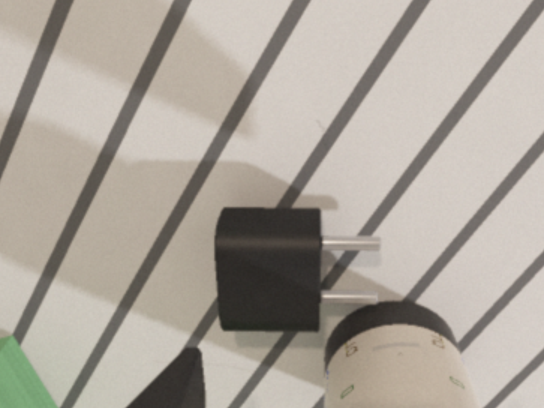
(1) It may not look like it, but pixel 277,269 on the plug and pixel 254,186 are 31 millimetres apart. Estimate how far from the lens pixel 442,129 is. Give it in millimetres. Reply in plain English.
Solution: The camera is 174 millimetres from pixel 442,129.
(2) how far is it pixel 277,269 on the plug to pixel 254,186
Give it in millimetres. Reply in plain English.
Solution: It comes to 31 millimetres.
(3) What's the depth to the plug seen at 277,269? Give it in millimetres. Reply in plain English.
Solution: The depth is 166 millimetres.
